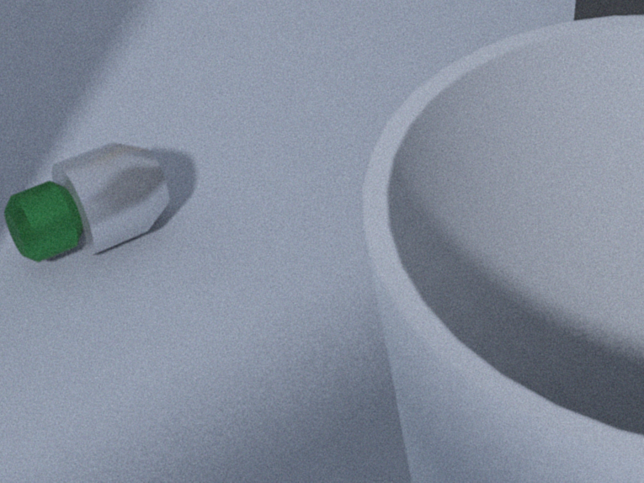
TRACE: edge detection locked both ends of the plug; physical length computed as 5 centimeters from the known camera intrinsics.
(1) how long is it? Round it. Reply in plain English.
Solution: It's 5 centimeters, as stated.
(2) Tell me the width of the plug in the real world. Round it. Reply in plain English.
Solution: 3 centimeters wide.
